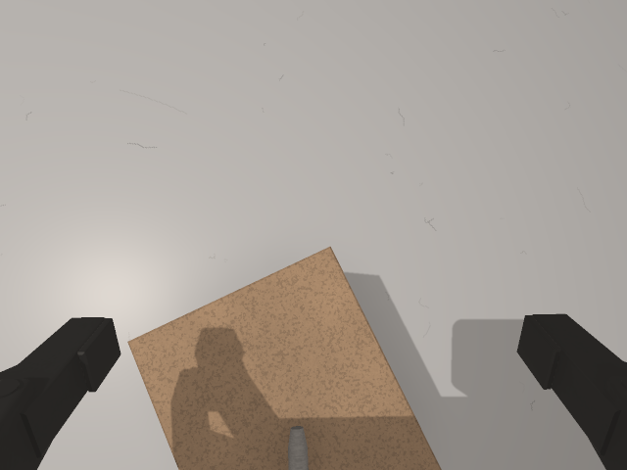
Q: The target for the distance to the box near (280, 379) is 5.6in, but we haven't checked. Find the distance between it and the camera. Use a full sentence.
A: Seen from the camera, the box near (280, 379) lies at a depth of 6.3in.
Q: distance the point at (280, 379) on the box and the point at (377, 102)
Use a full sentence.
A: From the point at (280, 379) on the box to the point at (377, 102) it is 7.9in.
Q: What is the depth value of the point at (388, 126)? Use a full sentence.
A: Along the camera's viewing axis, the point at (388, 126) is 10.9in out.
